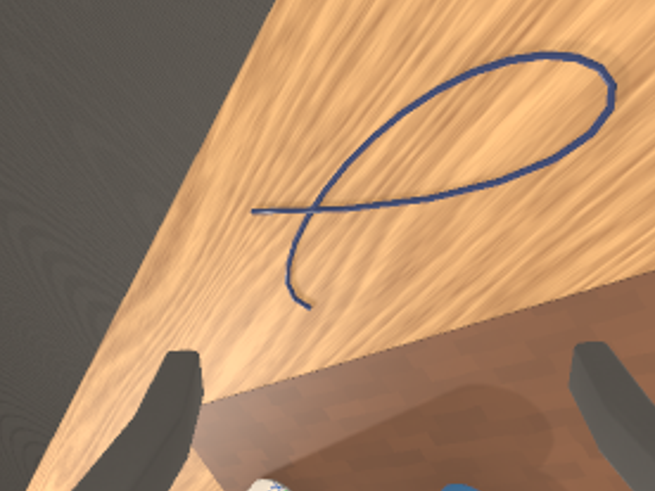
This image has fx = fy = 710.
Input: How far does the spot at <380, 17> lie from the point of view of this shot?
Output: 32.1 cm
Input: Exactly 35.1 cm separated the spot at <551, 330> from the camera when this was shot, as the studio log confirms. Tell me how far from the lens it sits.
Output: 35.1 cm
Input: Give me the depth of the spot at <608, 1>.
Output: 26.4 cm
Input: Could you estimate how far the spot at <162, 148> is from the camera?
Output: 158 cm
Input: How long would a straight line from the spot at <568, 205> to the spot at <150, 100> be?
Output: 133.9 cm
